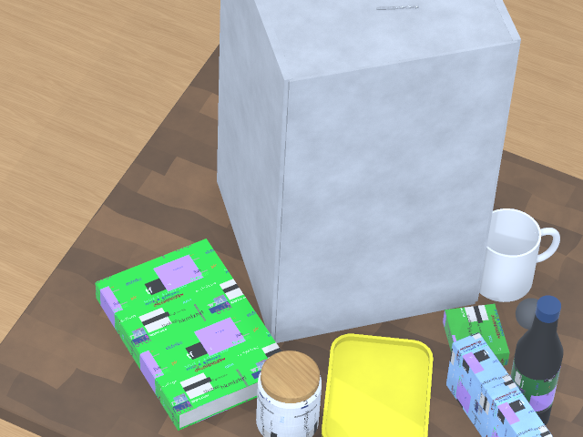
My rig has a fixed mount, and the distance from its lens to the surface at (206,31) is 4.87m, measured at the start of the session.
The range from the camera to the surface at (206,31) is 4.87m.
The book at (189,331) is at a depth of 3.13m.
